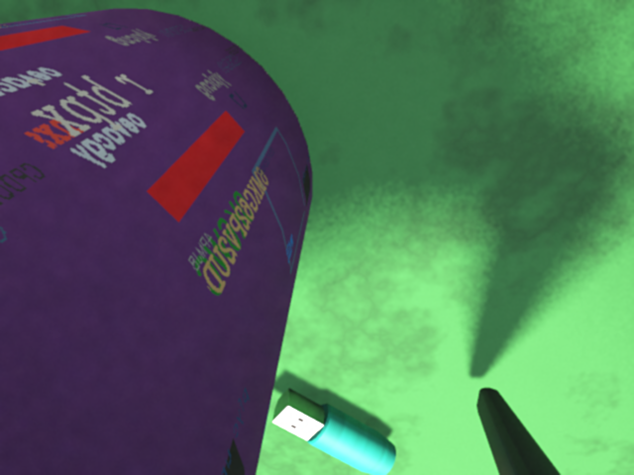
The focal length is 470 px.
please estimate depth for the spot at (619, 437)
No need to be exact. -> 14 centimetres
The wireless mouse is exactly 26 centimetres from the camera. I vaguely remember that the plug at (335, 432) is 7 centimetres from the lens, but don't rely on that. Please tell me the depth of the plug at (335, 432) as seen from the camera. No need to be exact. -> 13 centimetres
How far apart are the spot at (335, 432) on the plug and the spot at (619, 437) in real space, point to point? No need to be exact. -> 8 centimetres
